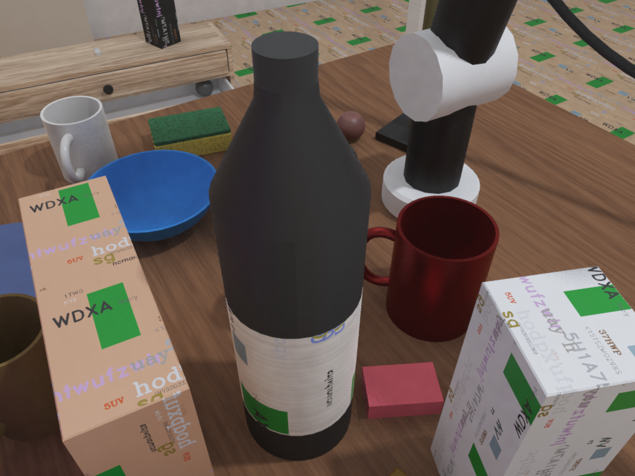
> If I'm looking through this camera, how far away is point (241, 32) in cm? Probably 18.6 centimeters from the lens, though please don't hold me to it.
About 280.2 centimeters.
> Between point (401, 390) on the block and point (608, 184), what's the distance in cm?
About 42.9 centimeters.
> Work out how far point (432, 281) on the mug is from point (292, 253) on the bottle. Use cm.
About 21.6 centimeters.
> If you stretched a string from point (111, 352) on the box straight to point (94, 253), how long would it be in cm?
About 8.3 centimeters.
